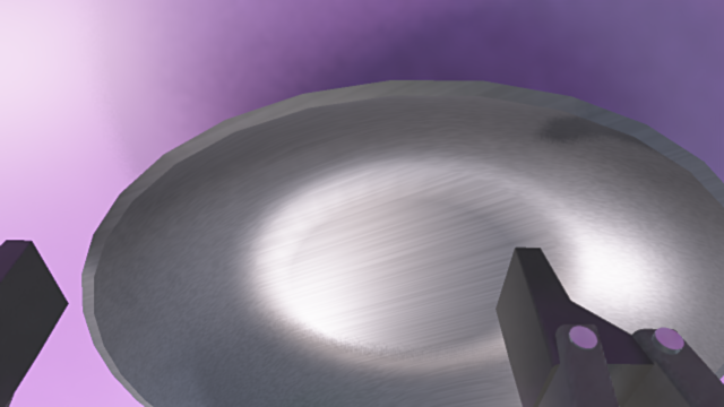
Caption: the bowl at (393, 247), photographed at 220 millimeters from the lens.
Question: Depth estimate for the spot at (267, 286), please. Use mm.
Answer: 241 millimeters

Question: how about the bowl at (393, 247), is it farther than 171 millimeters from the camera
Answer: yes

